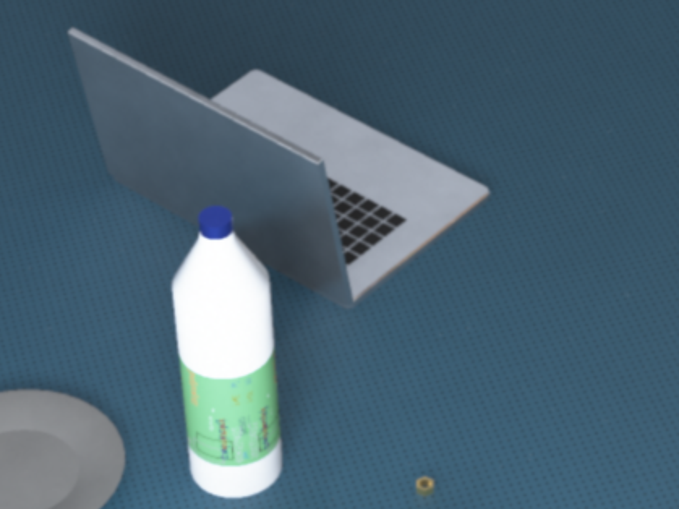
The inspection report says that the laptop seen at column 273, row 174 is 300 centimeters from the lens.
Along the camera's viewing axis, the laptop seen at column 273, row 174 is 300 centimeters out.
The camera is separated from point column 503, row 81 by 337 centimeters.
